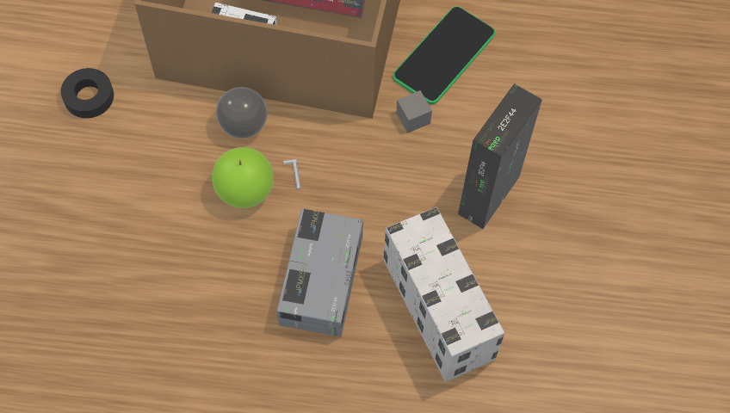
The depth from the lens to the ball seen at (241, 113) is 147 centimetres.
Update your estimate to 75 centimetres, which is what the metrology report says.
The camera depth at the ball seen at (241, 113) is 75 centimetres.
